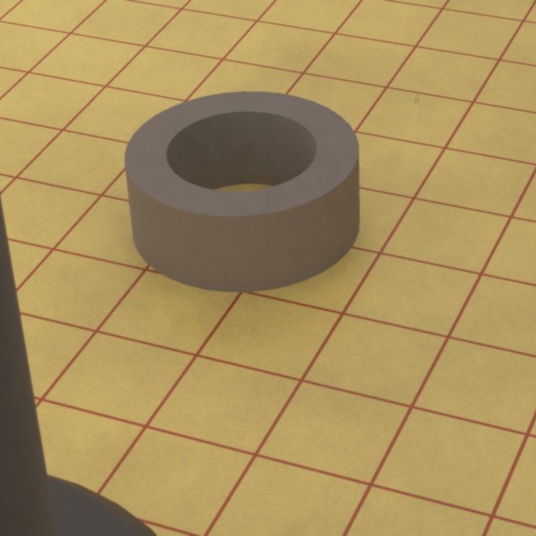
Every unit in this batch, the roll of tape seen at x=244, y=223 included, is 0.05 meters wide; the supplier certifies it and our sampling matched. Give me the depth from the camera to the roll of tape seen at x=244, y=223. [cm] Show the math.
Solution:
Real size ≈ 5.0 cm (as stated)
Edge pixels: (128, 193), (359, 189)
Apparent size = sqrt((359 - 128)^2 + (193 - 189)^2) = 231 px
Focal length ≈ 1610 px
Depth = focal length * real size / apparent size = 1610 * 5.0 / 231 = 34.8 cm
